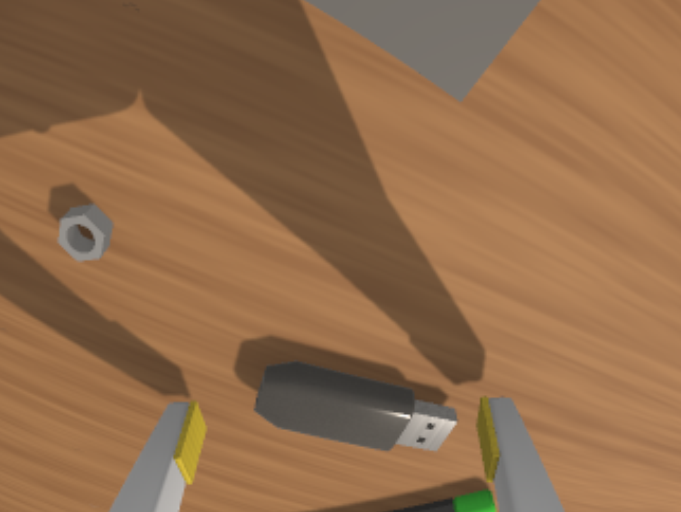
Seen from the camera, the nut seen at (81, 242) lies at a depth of 0.099 meters.
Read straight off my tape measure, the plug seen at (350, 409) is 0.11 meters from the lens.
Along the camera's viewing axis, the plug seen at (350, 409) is 0.11 meters out.
